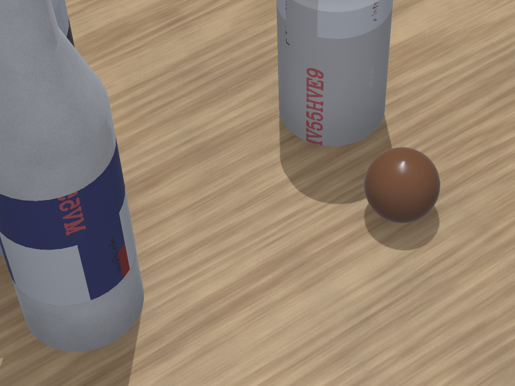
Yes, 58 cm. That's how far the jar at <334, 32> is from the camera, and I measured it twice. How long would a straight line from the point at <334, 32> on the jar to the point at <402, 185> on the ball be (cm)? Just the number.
8.5

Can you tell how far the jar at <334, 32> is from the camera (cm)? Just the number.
58

